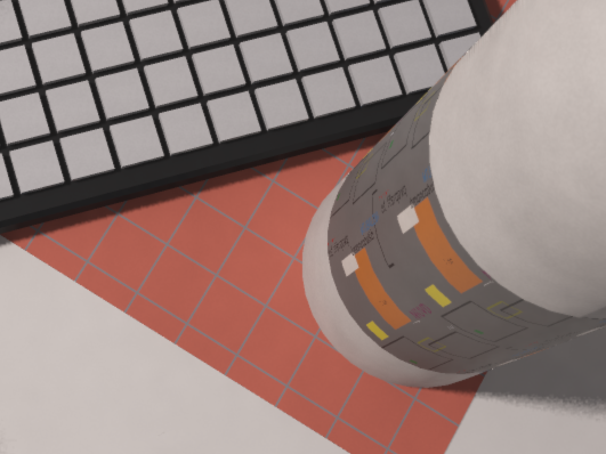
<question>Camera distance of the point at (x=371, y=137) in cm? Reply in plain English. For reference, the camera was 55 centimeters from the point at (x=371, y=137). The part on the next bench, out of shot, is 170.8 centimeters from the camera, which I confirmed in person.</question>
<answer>It's 55 centimeters, as stated.</answer>
